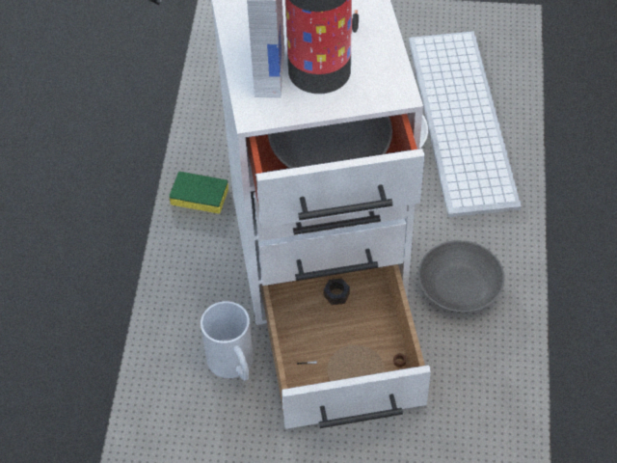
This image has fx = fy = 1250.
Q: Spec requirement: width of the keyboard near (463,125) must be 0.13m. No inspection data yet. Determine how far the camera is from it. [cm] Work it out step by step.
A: Real span ≈ 12.8 cm
Opposite edges: (429, 131), (496, 116)
Apparent span = √((496 − 429)² + (131 − 116)²) = 69 px
Depth = focal length × real span / apparent span = 1250 × 12.8 / 69 = 231.9 cm
